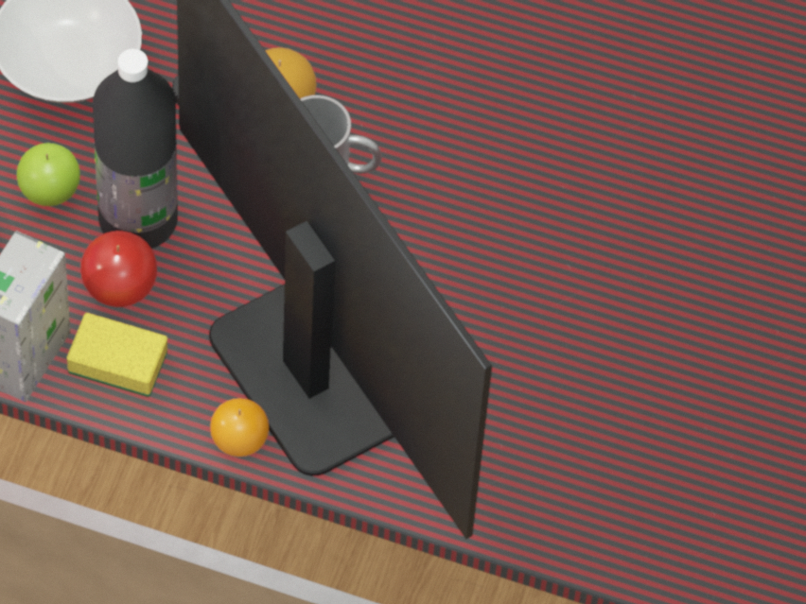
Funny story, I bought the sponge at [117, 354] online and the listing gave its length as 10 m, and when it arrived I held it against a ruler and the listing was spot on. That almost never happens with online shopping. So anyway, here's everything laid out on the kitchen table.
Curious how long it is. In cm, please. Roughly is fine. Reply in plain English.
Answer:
Roughly 10 centimeters. The 10 m figure must have the wrong number or unit.
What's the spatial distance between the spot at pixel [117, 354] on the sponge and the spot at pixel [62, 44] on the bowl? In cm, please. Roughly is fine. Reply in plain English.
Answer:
It comes to 43 centimeters.
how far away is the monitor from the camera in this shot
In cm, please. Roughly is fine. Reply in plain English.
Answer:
Roughly 421 centimeters.
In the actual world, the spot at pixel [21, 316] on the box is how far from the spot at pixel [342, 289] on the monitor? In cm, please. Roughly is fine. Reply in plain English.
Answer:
They're about 34 centimeters apart.
